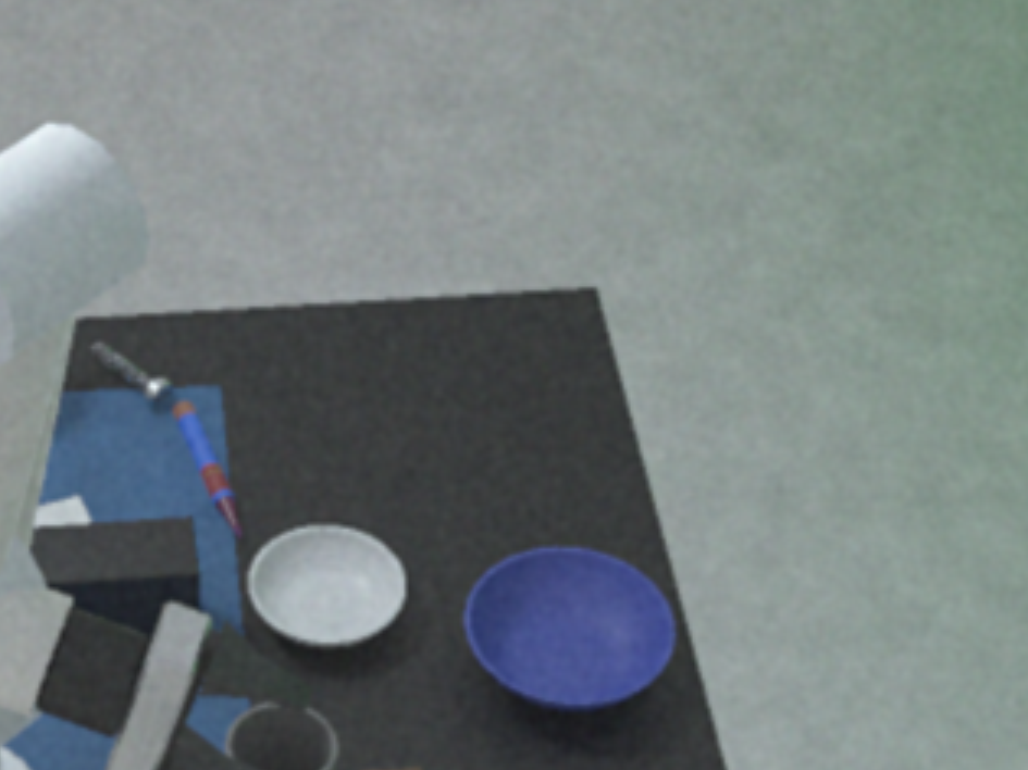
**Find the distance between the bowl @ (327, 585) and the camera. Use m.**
2.15 m

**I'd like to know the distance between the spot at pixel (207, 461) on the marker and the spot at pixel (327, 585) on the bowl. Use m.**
0.14 m

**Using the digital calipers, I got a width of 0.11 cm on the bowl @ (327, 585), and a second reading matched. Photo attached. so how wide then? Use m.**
About 0.11 m, going by the photo. Is 0.11 cm a typo?

